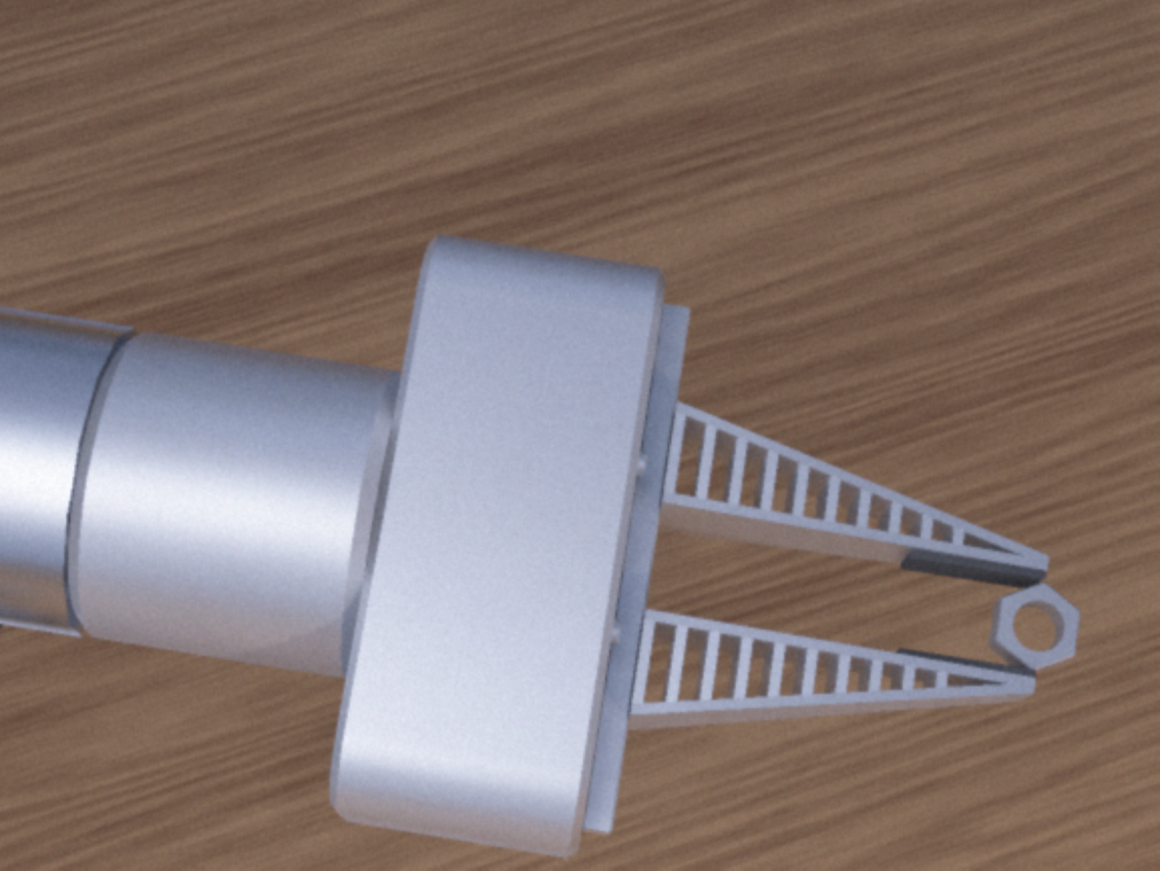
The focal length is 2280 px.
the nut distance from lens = 463 mm
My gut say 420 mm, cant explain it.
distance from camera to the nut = 463 mm
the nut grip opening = 17 mm
